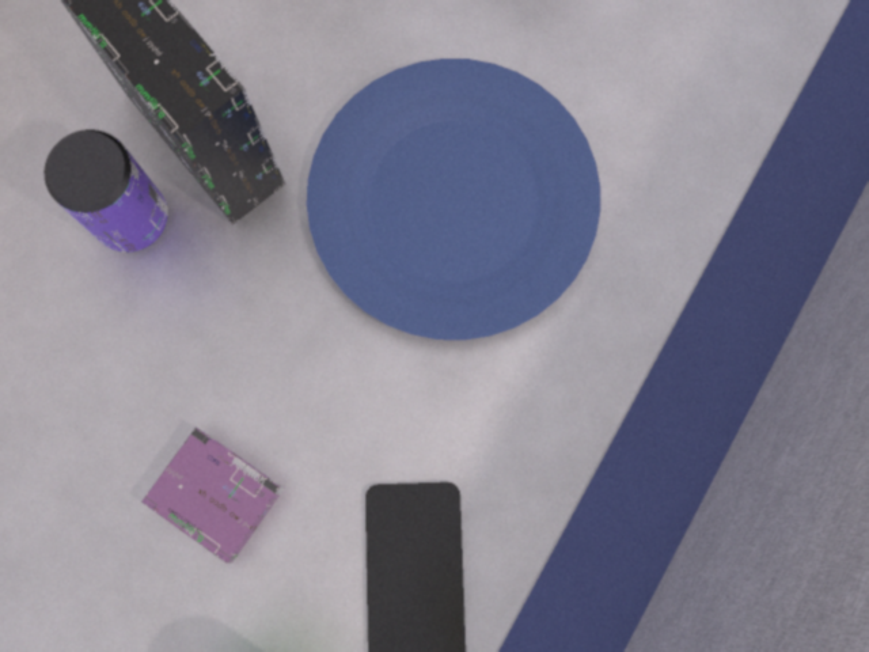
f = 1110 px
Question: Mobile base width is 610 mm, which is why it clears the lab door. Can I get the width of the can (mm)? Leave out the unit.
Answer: 61

